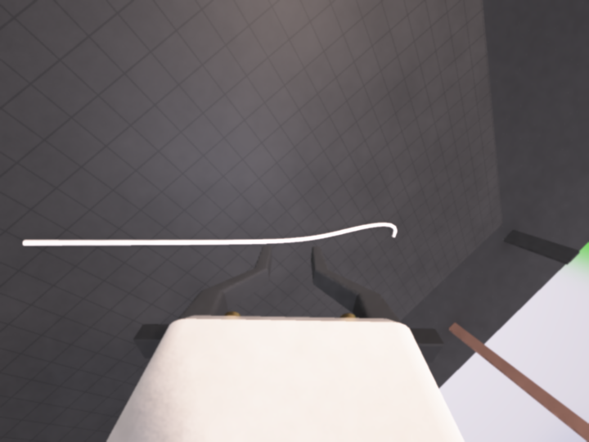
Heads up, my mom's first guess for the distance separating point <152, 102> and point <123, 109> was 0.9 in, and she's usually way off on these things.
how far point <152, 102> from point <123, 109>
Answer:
0.7 in.
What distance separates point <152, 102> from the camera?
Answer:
6 in.
